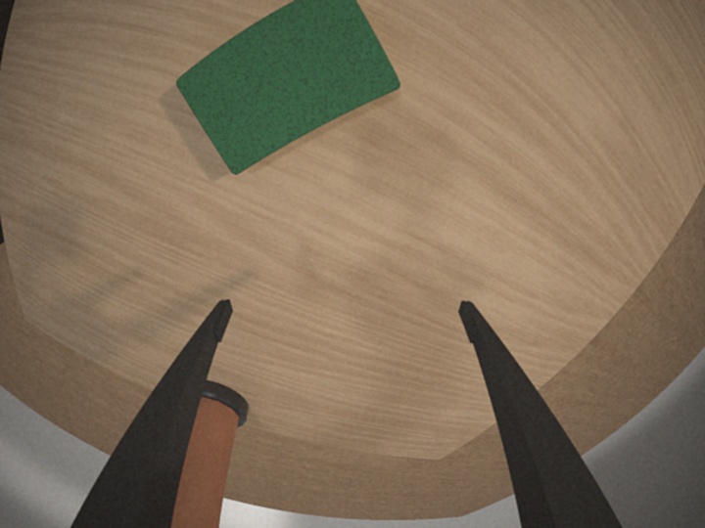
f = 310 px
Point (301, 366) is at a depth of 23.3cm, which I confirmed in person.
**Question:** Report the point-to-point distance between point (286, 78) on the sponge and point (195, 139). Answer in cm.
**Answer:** 6.2cm.

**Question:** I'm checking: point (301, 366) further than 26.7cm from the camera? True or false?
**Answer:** False.

